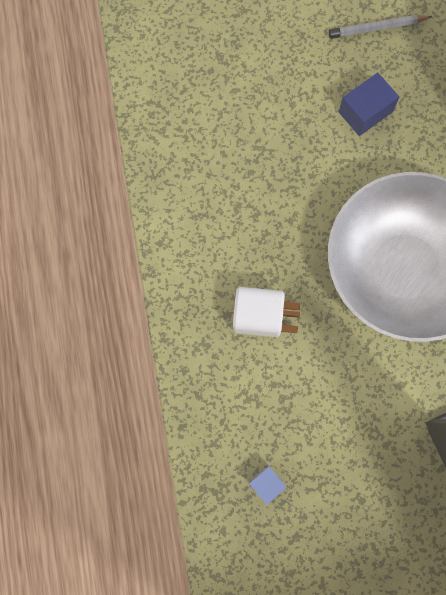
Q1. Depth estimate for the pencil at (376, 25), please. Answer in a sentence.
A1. The camera is separated from the pencil at (376, 25) by 723 millimeters.

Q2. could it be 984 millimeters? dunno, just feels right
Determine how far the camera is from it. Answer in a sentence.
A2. The z-distance from the camera to the pencil at (376, 25) is 723 millimeters.

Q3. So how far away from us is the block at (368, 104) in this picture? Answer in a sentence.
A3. The range from the camera to the block at (368, 104) is 681 millimeters.

